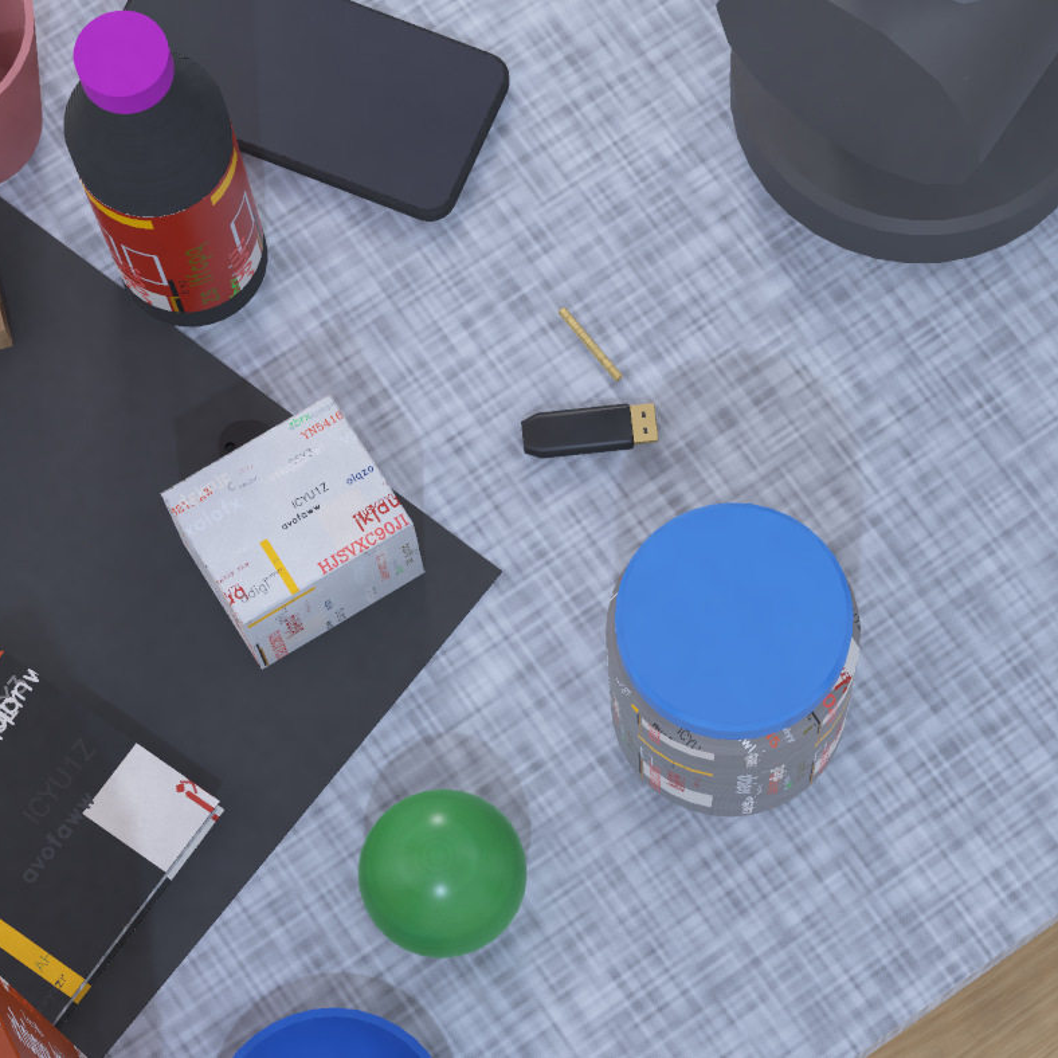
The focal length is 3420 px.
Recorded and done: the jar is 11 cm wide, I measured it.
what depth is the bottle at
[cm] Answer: About 151 cm.
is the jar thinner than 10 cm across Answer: No.
